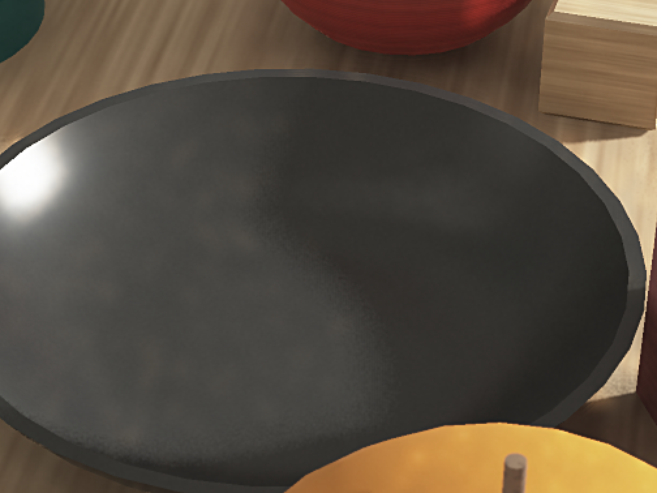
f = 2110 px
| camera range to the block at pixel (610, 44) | 42.5 cm. |
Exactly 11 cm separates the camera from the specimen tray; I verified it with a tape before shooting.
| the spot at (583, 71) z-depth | 43 cm. |
